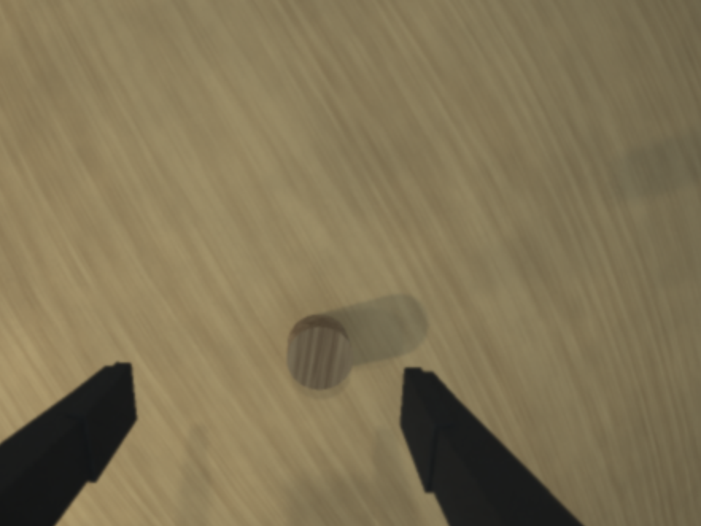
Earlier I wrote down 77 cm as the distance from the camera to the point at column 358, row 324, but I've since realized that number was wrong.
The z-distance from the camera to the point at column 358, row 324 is 25.7 cm.
